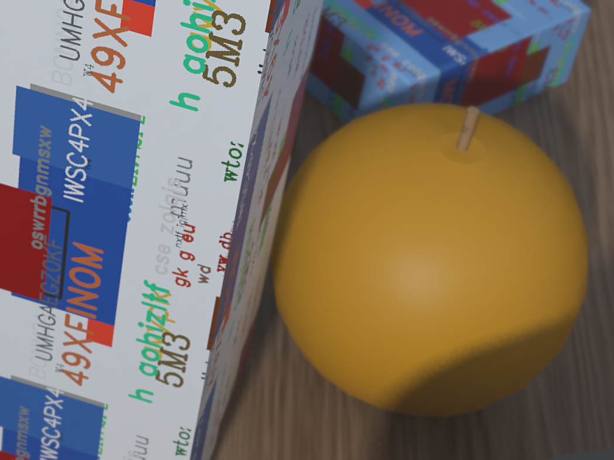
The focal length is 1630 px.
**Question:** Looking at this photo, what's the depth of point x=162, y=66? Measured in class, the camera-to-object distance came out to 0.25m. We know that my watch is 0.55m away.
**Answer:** 0.25m, going by the figure you gave.

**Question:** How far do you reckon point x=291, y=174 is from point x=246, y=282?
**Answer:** 0.112m

